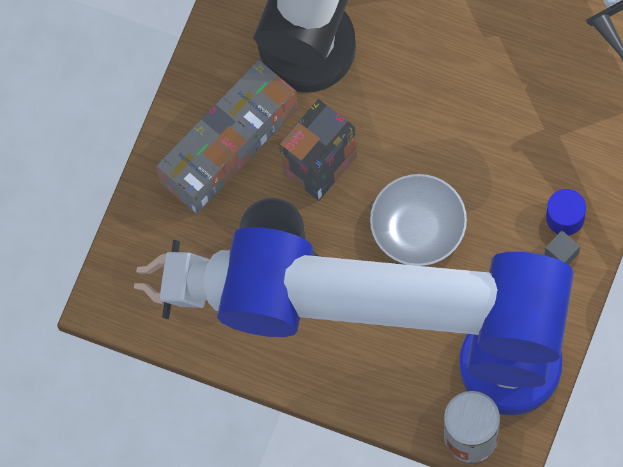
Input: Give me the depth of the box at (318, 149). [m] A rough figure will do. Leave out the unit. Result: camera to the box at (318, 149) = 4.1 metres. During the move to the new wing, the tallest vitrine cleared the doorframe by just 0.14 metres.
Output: 4.1
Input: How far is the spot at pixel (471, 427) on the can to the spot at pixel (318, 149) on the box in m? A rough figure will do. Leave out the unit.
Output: 0.4
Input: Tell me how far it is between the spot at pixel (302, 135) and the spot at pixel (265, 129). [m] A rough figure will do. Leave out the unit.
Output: 0.1
